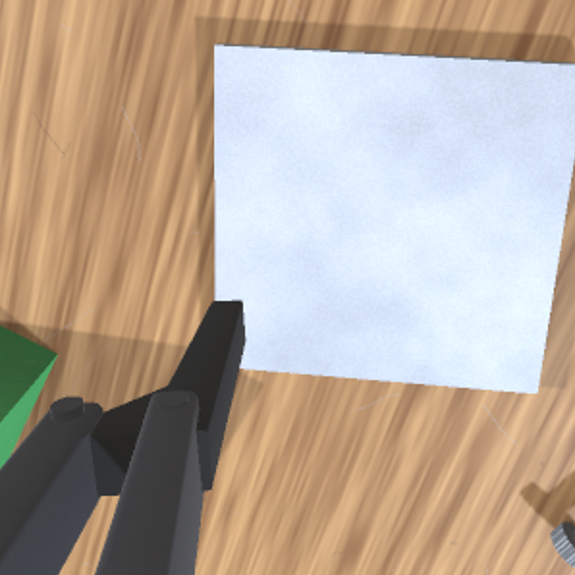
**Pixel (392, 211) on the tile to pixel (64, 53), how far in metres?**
~0.112 meters

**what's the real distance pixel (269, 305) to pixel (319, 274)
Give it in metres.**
~0.02 meters

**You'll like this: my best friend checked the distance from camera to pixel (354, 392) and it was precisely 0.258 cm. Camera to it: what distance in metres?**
It looks closer to 0.258 meters, so I'd double-check that 0.258 cm.

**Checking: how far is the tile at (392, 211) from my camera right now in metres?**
~0.221 meters

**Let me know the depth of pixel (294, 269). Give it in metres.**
~0.234 meters

